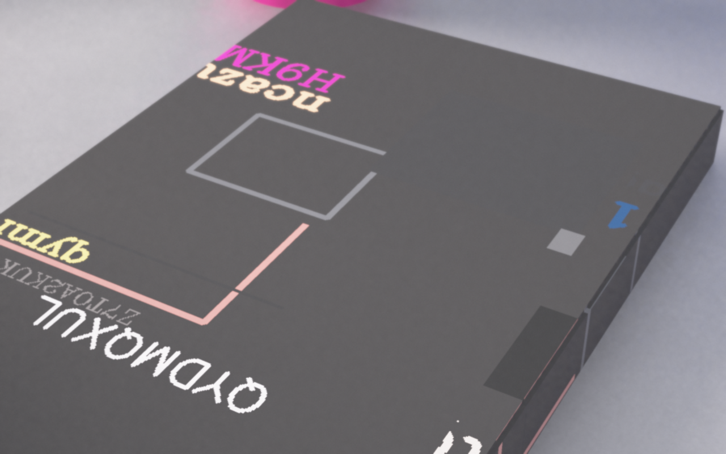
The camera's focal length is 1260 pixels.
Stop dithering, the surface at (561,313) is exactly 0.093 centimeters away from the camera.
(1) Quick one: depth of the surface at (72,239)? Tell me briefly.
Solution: About 30.7 centimeters.
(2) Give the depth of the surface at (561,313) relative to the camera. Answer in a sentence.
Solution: It looks closer to 28.4 centimeters, so I'd double-check that 0.093 centimeters.
